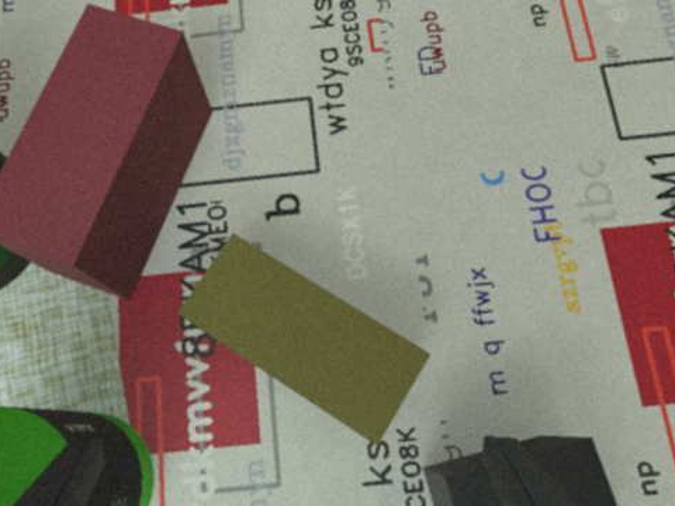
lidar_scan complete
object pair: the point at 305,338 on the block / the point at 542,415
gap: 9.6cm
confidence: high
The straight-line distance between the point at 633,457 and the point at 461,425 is 6.2cm.
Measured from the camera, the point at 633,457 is 23.2cm away.
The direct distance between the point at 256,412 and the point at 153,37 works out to 14.2cm.
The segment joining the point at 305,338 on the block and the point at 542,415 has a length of 9.6cm.
